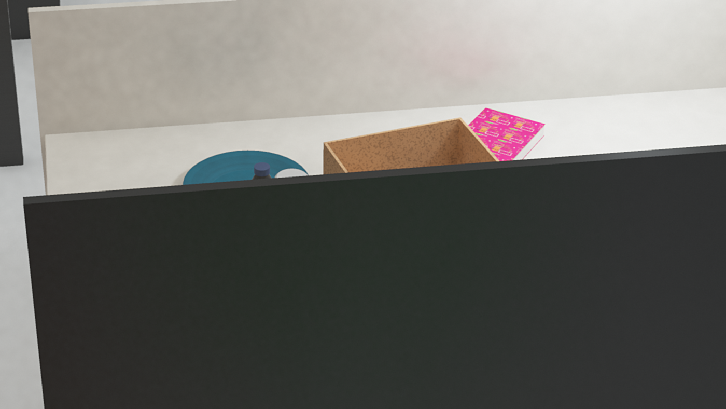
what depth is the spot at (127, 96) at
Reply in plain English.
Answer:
Around 11.8 feet.
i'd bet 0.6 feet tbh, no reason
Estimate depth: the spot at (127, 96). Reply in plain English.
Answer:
11.8 feet, roughly.
